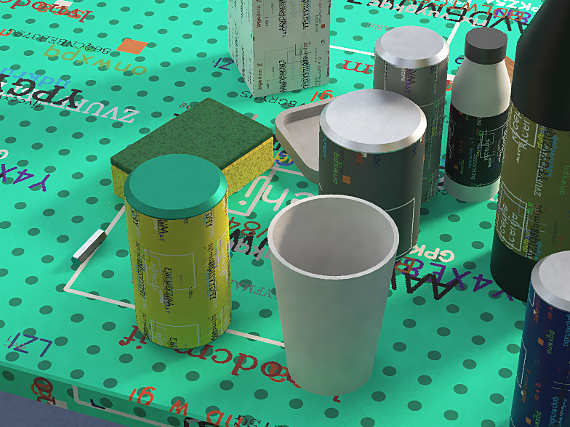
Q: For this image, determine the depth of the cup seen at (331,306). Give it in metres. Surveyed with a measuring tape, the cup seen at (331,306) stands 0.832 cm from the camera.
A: Roughly 0.832 metres. The 0.832 cm figure must have the wrong number or unit.
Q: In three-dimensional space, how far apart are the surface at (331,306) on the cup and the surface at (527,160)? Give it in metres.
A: About 0.17 metres.
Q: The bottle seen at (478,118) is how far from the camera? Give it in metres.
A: Approximately 1.001 metres.
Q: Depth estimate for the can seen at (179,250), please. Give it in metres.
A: Maybe 0.868 metres.
